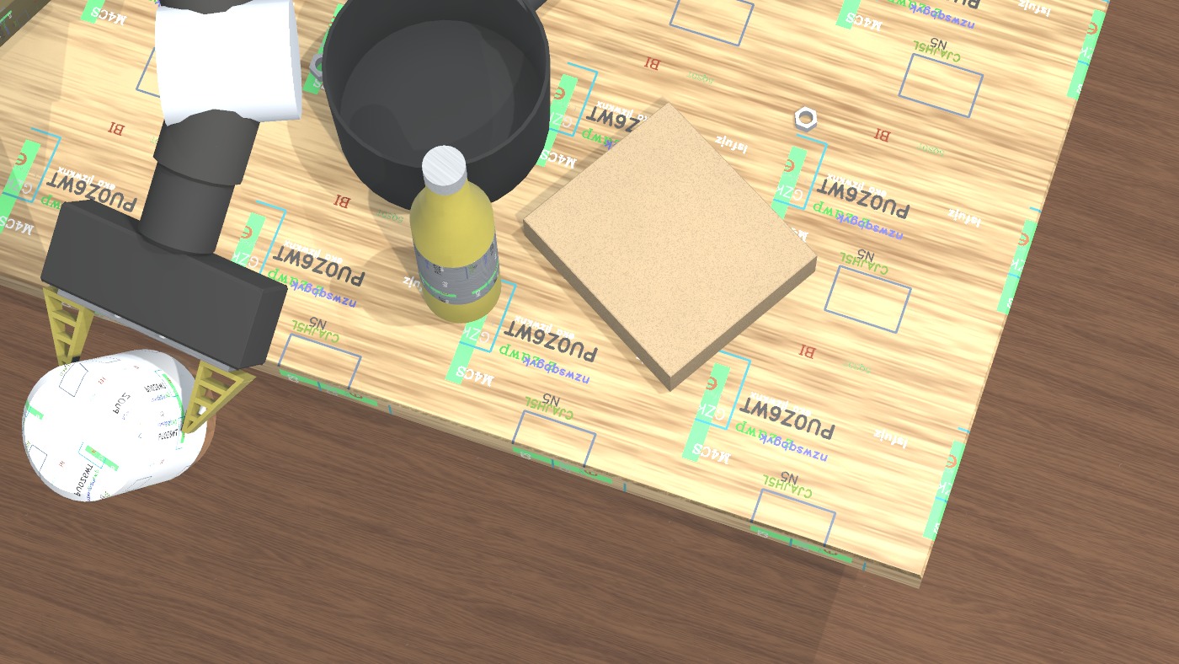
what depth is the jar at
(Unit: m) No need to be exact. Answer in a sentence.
The distance between the lens and the jar is 1.9 metres.

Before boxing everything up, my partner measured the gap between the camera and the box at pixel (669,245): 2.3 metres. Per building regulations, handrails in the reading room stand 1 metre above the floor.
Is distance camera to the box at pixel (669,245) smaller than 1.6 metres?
no

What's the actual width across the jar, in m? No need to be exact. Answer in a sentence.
The span of the jar from edge to edge is 0.1 metres.

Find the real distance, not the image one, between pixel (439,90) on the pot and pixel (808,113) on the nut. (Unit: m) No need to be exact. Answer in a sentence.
A string stretched from pixel (439,90) on the pot to pixel (808,113) on the nut would measure 0.3 metres.

